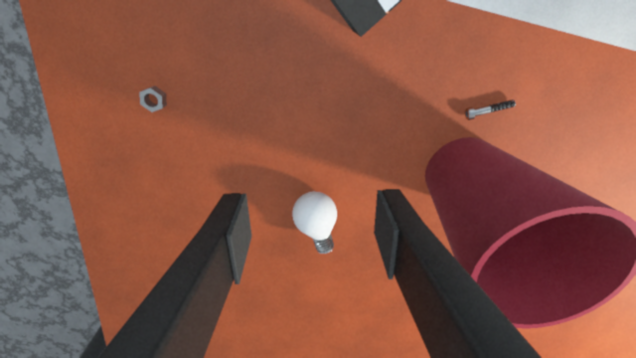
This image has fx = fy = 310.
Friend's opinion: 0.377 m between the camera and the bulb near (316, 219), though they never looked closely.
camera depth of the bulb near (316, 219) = 0.203 m.
